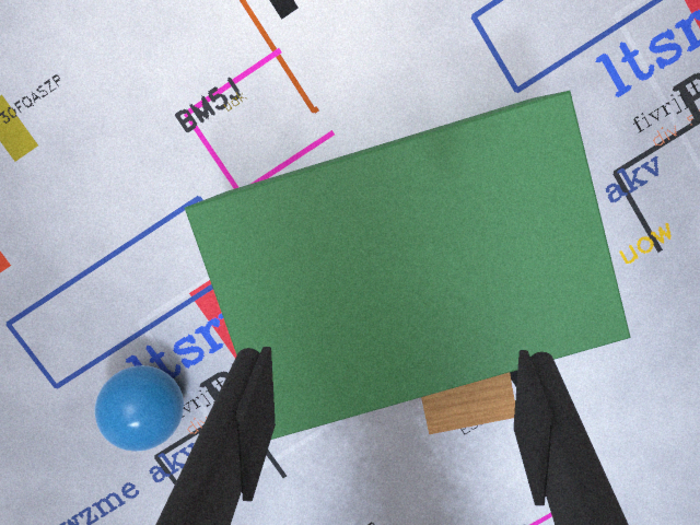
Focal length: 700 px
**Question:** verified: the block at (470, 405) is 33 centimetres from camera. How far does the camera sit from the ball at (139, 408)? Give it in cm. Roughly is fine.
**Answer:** ~32 centimetres

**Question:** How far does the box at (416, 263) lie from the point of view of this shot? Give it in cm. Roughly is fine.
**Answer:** ~27 centimetres

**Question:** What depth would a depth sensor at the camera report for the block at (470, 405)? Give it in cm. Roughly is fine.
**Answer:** 33 centimetres

